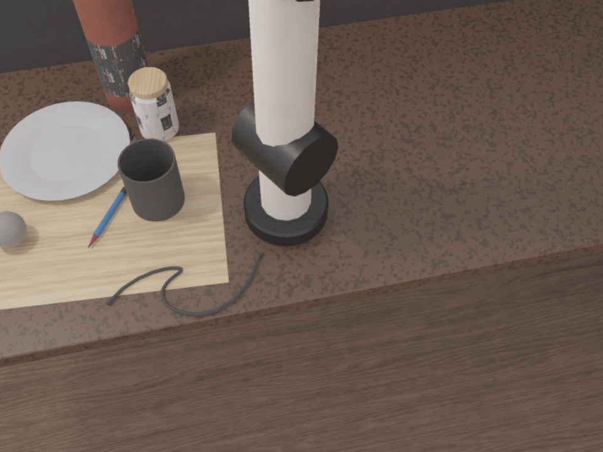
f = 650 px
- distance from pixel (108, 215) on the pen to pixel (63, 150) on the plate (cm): 17.4
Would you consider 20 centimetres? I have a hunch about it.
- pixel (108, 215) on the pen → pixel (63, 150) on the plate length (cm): 17.4
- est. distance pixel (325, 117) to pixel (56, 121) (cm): 48.3
